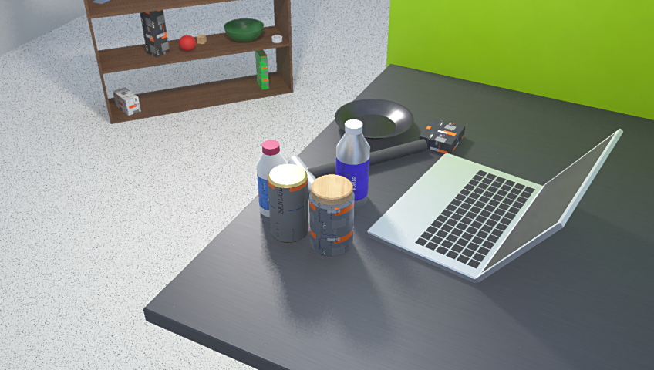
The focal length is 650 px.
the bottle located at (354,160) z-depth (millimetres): 1130
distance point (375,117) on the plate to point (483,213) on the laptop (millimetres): 394
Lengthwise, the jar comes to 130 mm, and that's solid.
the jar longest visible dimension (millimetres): 130
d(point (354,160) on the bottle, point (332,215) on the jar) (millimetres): 141
